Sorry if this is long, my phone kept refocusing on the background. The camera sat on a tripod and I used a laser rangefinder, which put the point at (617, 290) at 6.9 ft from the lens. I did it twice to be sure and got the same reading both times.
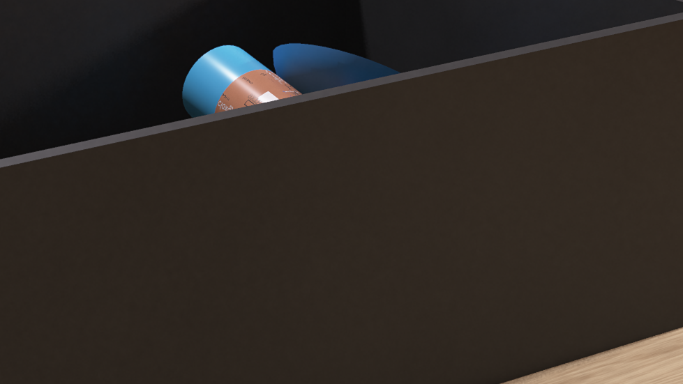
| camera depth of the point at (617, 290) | 6.9 ft |
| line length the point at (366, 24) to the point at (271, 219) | 1.9 ft |
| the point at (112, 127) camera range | 7.6 ft |
